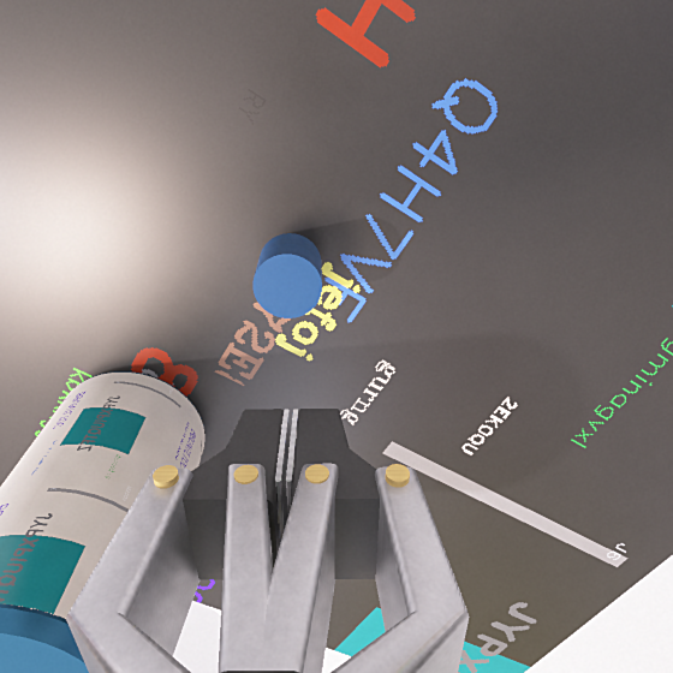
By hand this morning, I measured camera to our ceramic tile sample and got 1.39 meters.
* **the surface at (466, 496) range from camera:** 0.28 meters.
